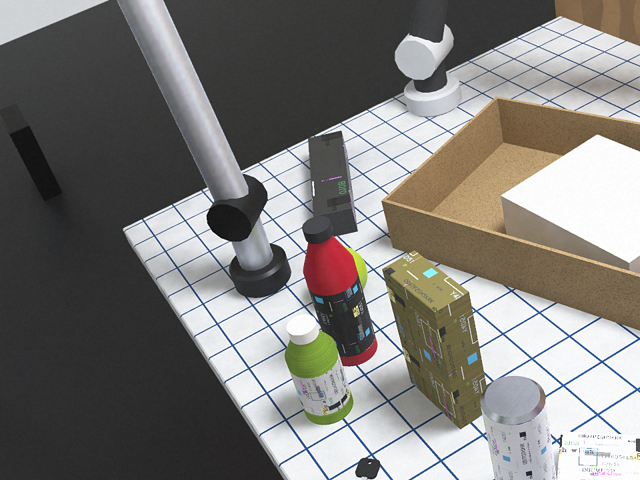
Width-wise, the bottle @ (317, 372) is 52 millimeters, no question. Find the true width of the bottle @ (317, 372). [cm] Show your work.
Actual size ~ 5.2 cm (given)
There's nothing to calculate: the width is 5.2 cm.
